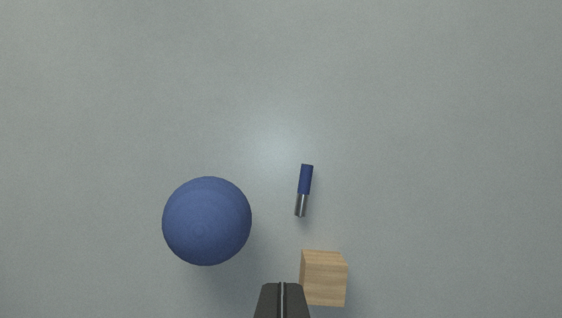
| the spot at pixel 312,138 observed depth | 11.4 inches |
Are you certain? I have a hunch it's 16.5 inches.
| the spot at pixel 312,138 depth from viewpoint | 11.4 inches |
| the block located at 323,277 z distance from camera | 10.4 inches |
